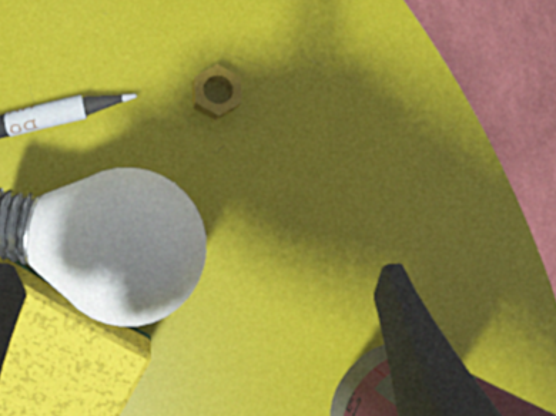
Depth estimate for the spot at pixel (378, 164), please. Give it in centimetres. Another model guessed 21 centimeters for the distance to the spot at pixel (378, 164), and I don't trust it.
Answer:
20.4 cm
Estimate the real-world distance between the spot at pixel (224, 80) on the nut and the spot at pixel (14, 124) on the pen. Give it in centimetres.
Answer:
8.9 cm
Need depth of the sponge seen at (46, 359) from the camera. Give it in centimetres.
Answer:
13.6 cm
